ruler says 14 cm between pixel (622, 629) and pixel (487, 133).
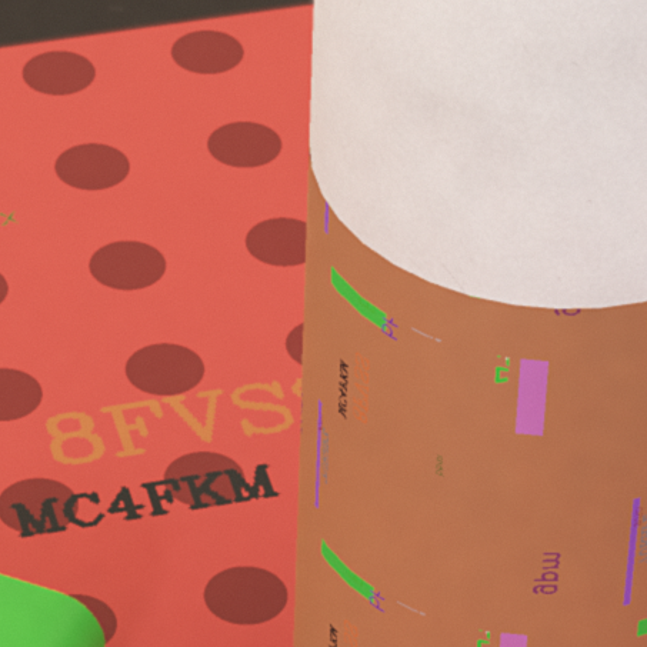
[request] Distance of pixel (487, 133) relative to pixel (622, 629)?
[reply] 14 cm.
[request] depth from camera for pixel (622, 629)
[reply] ~97 cm.
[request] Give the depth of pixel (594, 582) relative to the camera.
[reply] ~96 cm.
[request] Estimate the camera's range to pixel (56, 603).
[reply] ~108 cm.
